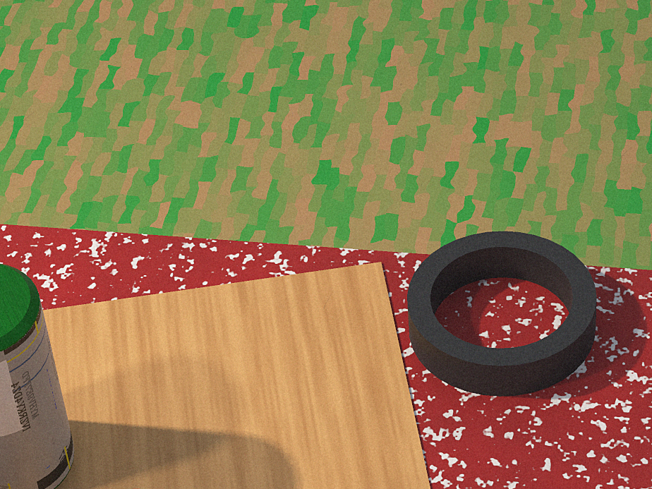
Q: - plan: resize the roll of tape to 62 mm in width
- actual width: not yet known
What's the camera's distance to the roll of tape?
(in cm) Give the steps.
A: Real span ≈ 9.9 cm
Endpoints: (408, 313), (595, 313)
Span in the image = 595 - 408 = 187 px
Focal length ≈ 2170 px
Distance from the camera = focal length * real span / span in the image = 2170 * 9.9 / 187 = 114.9 cm
